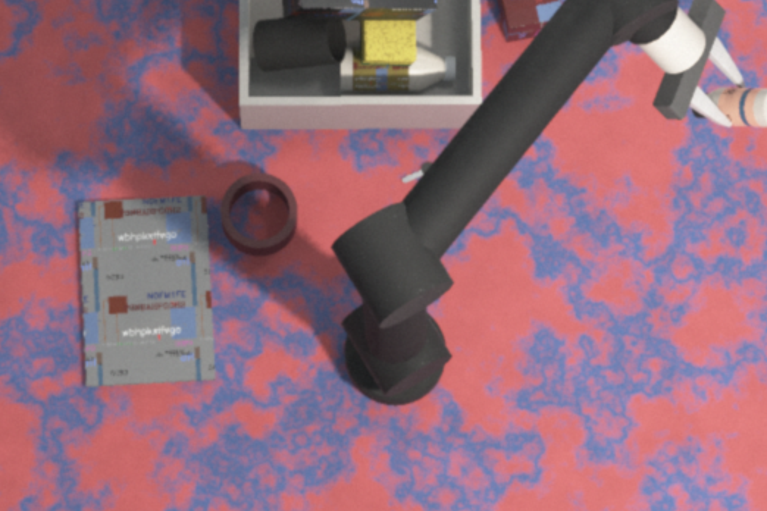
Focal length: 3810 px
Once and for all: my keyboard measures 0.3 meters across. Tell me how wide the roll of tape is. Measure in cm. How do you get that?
Depth: about 476.6 cm
Edge pixels: (221, 215), (297, 215)
Apparent size = 297 - 221 = 76 px
True size = depth * apparent size / focal length = 476.6 * 76 / 3810 = 9.5 cm
